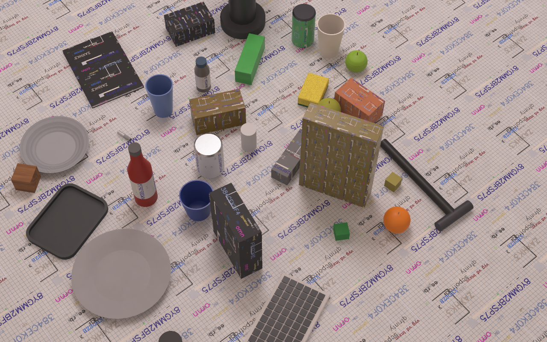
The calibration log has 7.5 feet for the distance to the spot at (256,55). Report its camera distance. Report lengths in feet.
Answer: 7.5
